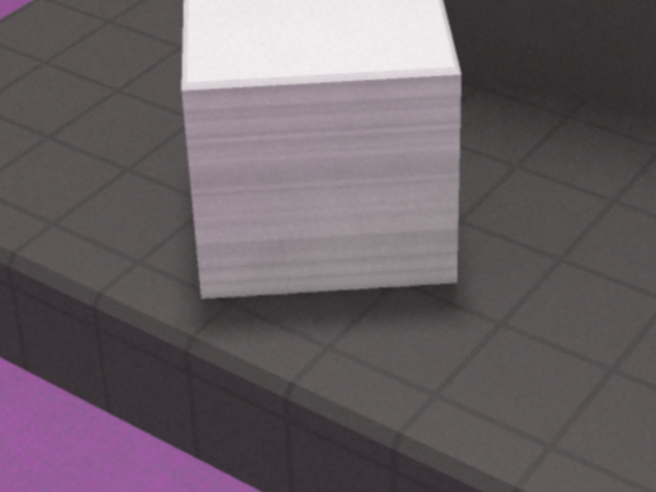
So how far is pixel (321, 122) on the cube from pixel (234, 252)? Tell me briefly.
About 3 cm, straight-line.
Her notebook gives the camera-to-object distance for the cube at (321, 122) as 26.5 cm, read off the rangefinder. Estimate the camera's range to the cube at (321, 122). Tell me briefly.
26.5 cm.
